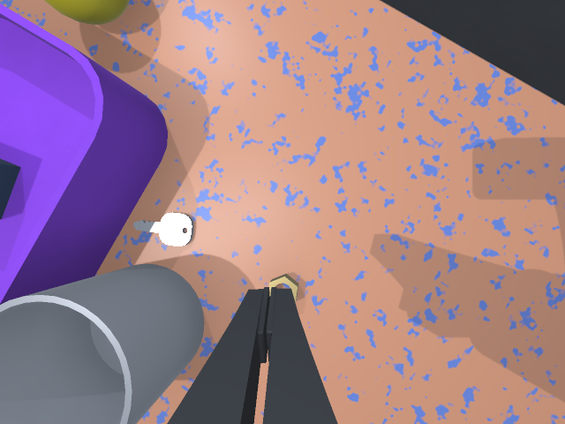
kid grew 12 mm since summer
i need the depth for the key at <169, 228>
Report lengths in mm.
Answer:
It's about 216 mm away.
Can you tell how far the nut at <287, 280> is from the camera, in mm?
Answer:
Its depth is about 199 mm.
